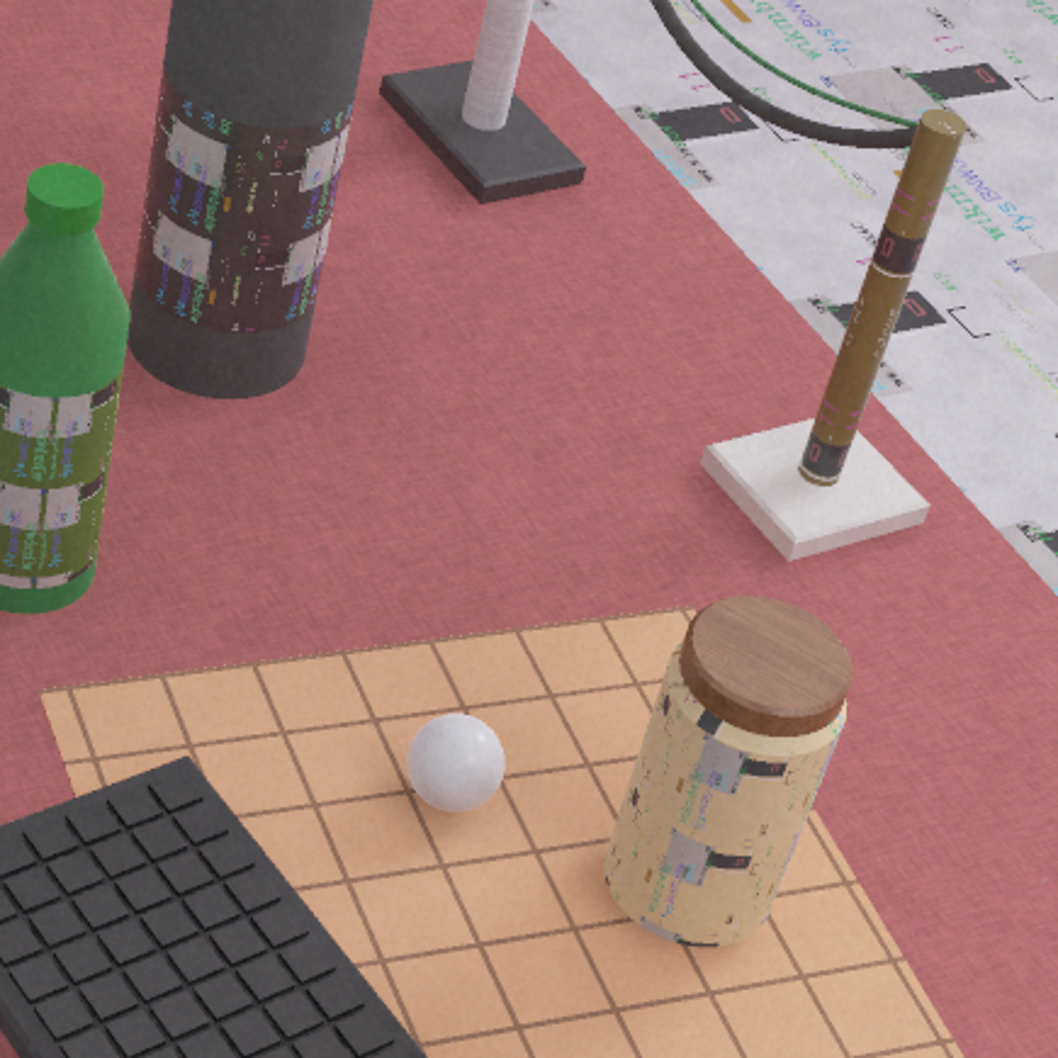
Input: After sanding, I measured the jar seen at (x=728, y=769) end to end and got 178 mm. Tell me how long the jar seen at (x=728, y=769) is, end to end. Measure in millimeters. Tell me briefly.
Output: It's 178 mm long.
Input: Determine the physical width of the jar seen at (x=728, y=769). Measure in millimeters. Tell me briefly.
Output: 84 mm
